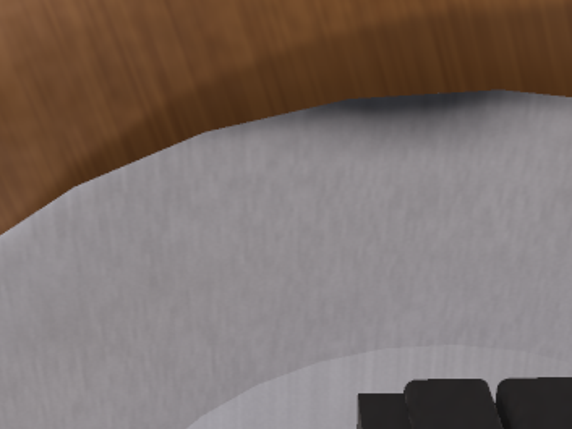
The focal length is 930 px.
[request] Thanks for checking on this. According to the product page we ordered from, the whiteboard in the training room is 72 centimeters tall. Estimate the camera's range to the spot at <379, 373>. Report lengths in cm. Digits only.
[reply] 17.5
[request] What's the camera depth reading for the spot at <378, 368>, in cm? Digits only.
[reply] 17.5
